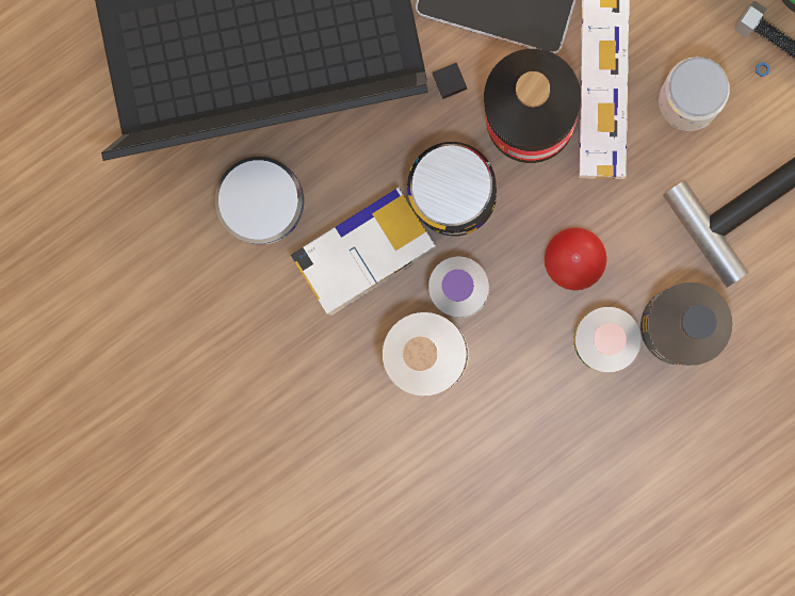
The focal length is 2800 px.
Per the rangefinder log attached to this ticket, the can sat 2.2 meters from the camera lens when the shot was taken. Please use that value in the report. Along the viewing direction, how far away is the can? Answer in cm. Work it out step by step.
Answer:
Distance from the camera ≈ 220.0 cm (your figure)
So the depth is 220.0 cm.
